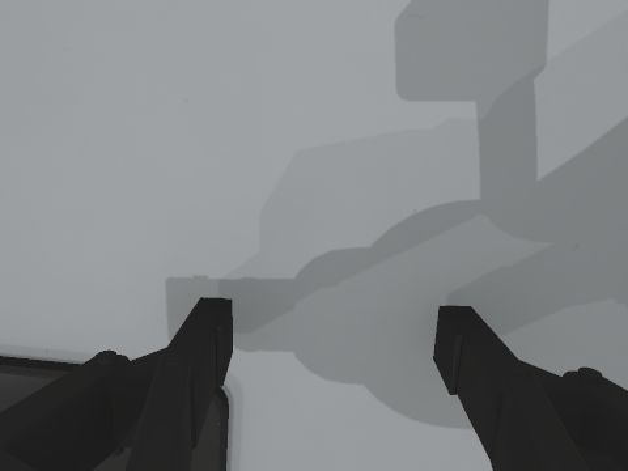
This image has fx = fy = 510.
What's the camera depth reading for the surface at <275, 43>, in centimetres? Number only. 13.6
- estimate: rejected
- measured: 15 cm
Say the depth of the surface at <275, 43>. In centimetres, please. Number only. 15
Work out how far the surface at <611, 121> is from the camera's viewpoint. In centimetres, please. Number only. 15.4
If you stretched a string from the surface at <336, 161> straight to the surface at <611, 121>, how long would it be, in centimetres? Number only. 8.2
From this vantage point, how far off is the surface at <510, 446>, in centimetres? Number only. 11.2
